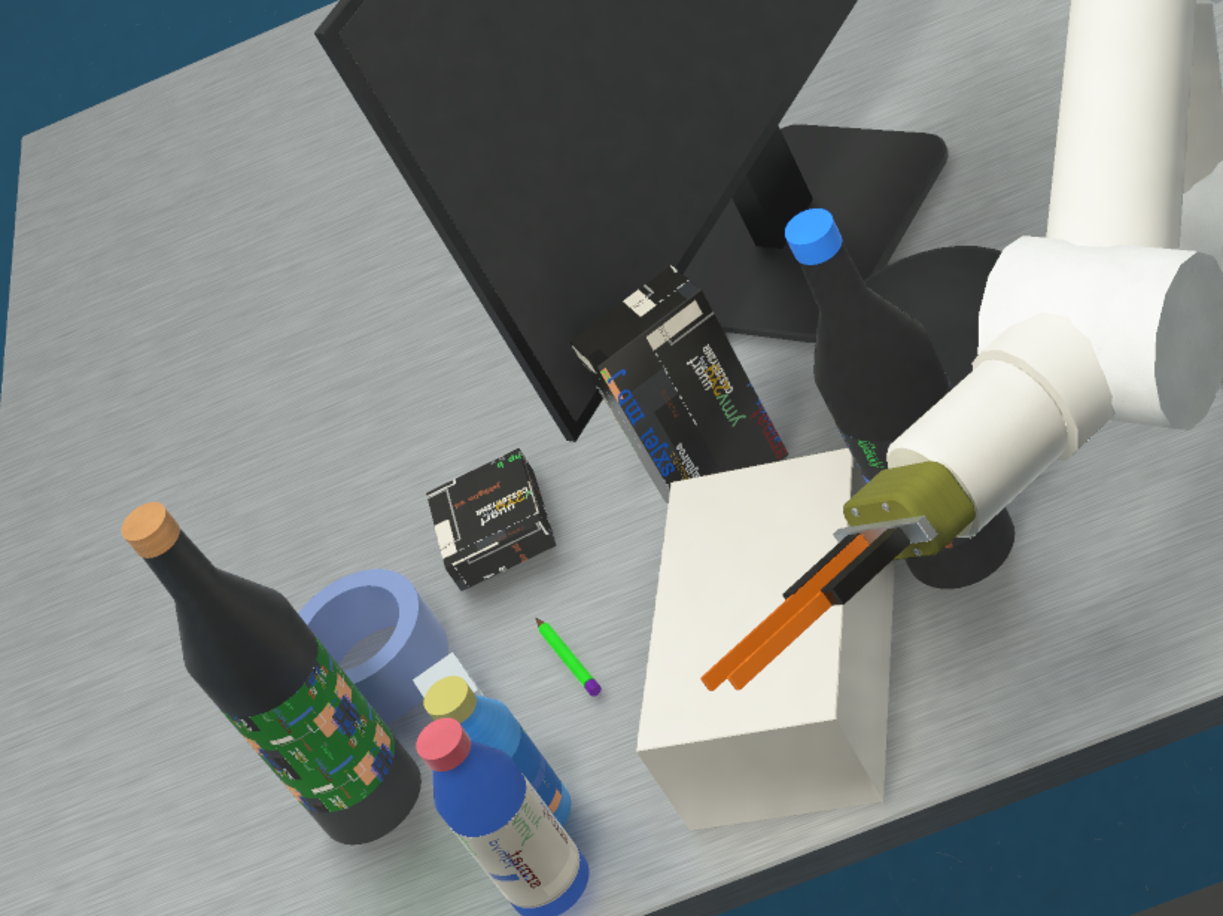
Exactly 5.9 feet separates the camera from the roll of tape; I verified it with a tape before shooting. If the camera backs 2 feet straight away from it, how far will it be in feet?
7.9 feet
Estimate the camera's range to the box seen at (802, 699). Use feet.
About 4.9 feet
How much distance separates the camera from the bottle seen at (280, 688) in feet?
About 5.1 feet
